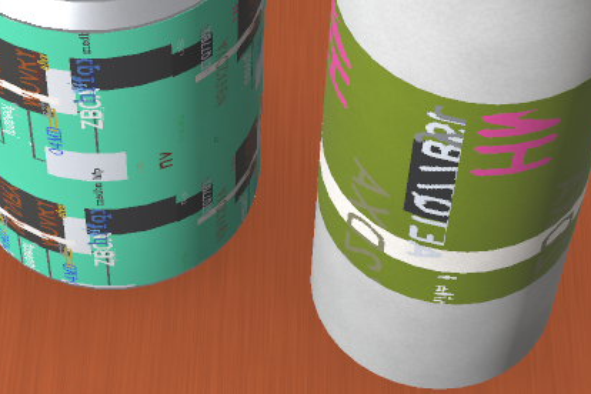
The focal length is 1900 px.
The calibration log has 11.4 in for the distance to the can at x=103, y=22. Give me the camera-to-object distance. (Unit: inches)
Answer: 11.4 in
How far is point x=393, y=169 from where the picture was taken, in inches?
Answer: roughly 11.7 in
